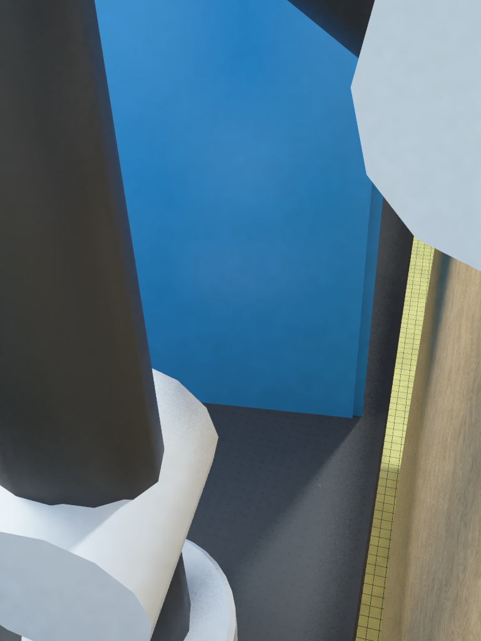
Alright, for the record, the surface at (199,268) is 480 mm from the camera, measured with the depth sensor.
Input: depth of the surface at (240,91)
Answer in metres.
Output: Approximately 0.395 meters.
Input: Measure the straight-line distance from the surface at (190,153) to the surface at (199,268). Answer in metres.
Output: Approximately 0.088 meters.
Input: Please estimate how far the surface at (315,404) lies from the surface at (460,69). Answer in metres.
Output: Approximately 0.42 meters.
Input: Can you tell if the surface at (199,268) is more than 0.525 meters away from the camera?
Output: Nope.
